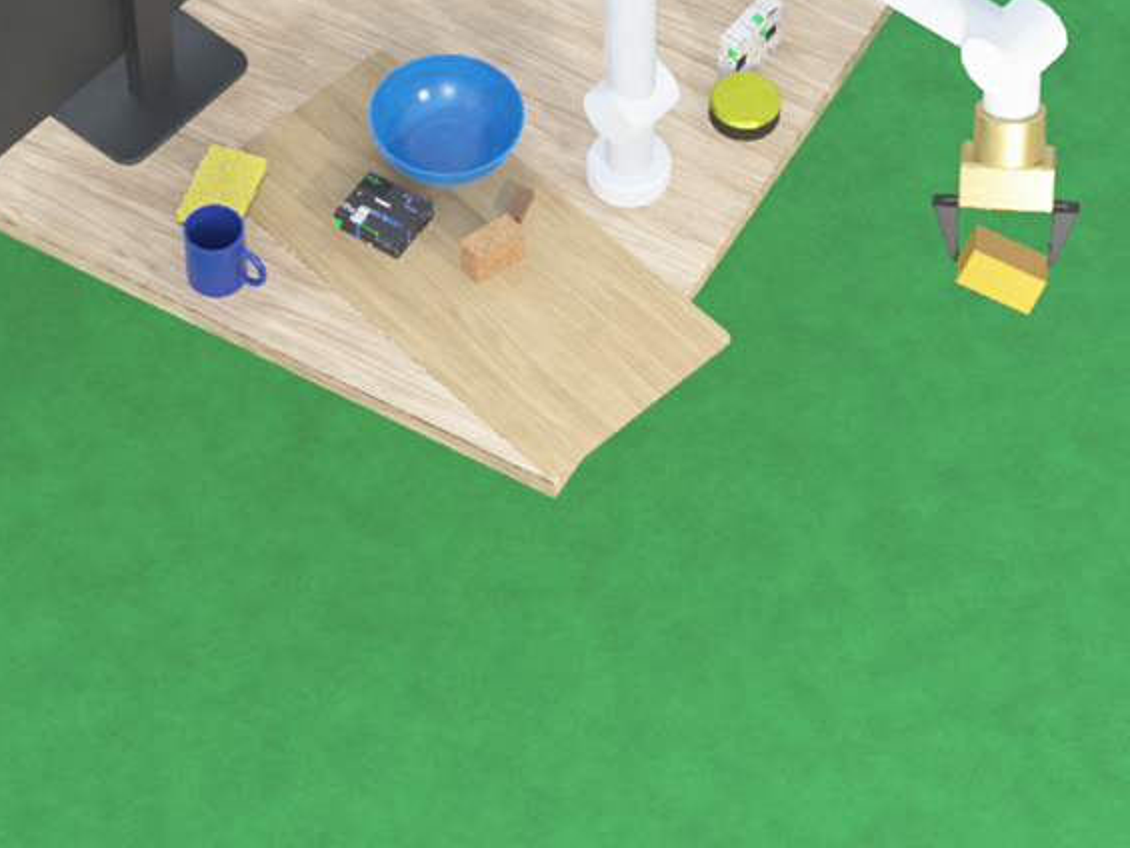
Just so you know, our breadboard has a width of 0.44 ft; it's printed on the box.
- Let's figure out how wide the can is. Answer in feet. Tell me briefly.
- 0.3 ft
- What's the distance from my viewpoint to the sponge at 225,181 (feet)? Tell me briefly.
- 17.3 ft, roughly.
